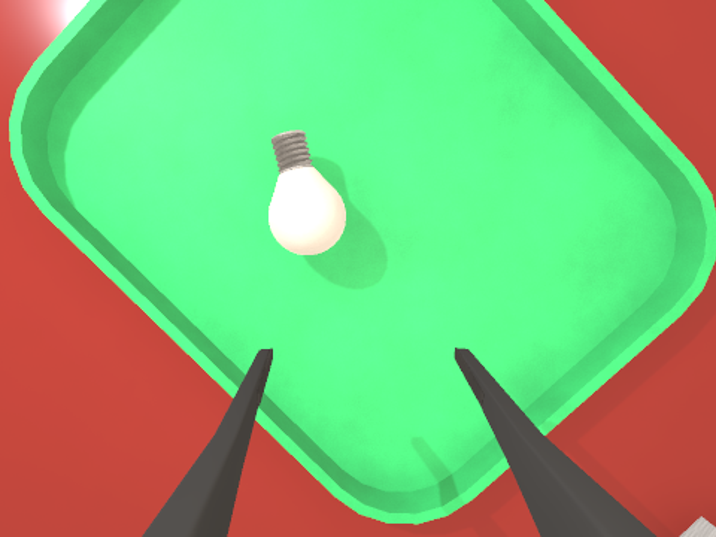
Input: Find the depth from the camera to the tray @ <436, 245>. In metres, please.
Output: Estimated at 0.213 meters.
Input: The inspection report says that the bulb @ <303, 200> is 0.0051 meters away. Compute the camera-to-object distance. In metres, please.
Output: 0.0051 meters can't be right. It looks like about 0.172 meters.
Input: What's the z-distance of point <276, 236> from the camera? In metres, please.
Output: Estimated at 0.182 meters.
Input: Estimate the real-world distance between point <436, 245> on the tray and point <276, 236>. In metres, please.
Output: Approximately 0.083 meters.
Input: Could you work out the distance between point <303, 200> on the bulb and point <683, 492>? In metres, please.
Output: Estimated: 0.261 meters.
